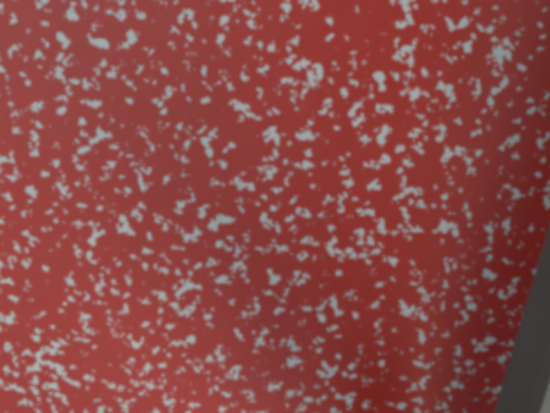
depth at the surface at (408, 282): 106 mm
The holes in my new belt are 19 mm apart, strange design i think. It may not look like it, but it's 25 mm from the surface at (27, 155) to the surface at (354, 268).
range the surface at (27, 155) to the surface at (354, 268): 25 mm
